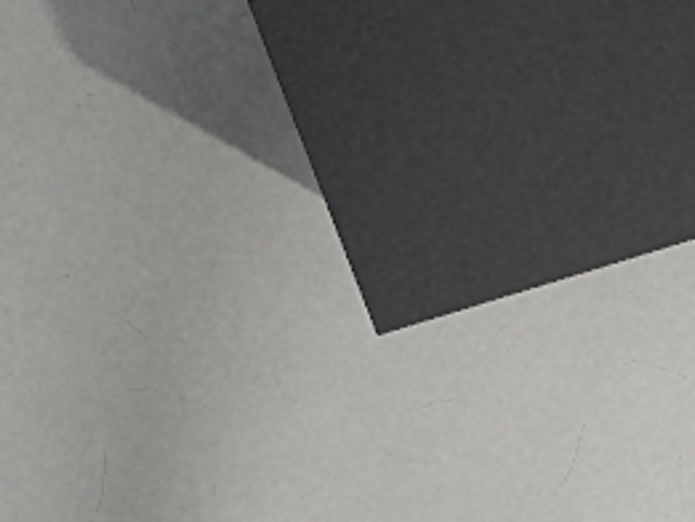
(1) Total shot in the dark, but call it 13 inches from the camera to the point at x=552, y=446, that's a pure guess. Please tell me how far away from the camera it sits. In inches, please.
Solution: Approximately 15.7 inches
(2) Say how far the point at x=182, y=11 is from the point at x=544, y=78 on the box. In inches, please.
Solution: Approximately 5.5 inches
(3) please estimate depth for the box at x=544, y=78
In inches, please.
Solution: Approximately 10.2 inches
